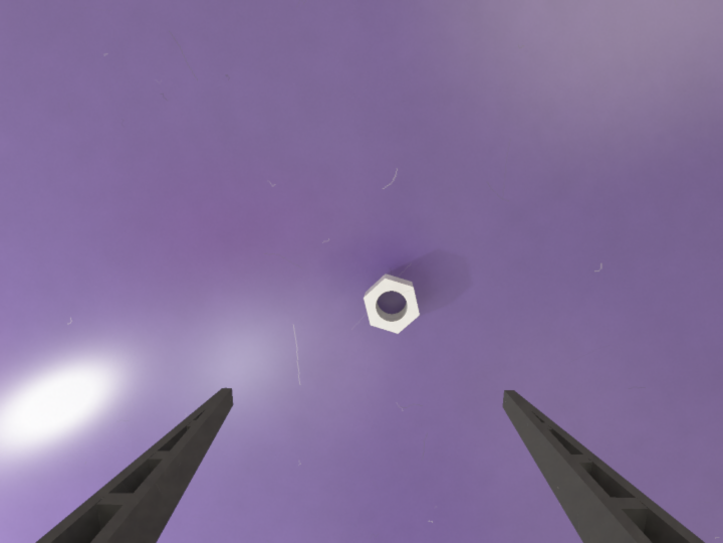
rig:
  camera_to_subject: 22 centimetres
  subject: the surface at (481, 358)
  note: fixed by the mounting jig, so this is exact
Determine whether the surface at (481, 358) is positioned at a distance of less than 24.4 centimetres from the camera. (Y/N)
Y
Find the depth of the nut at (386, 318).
That's 21 centimetres.
